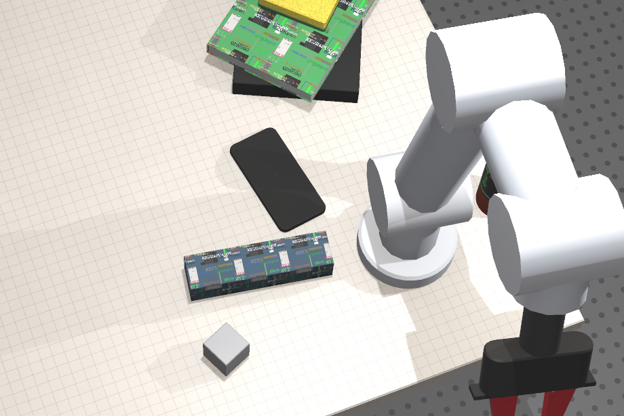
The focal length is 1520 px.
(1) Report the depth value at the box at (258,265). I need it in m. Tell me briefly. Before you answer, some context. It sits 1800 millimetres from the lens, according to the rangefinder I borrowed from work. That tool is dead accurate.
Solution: You said it's 1.8 metres.
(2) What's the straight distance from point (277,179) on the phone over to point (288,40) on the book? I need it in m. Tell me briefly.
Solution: It comes to 0.18 metres.
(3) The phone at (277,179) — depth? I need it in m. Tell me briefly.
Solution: 1.88 metres from the camera.
